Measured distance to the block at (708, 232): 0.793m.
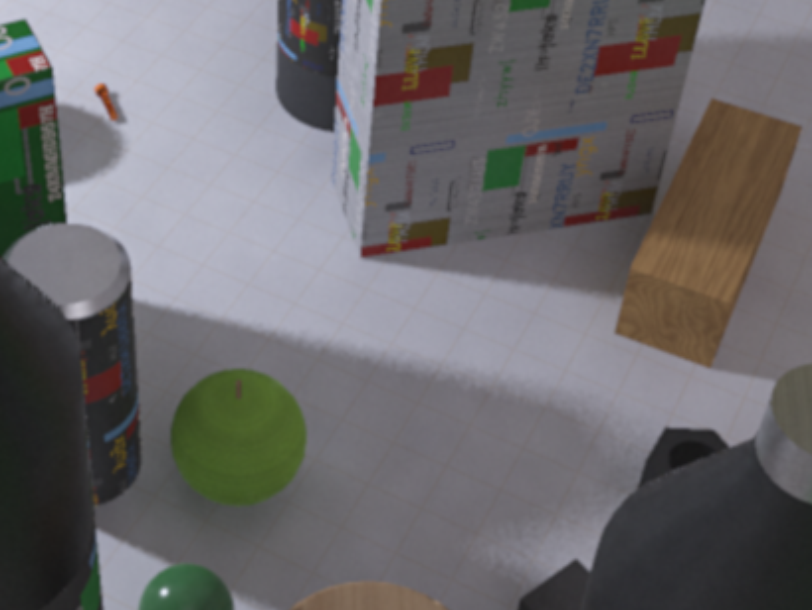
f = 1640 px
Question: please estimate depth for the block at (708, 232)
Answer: 0.793m

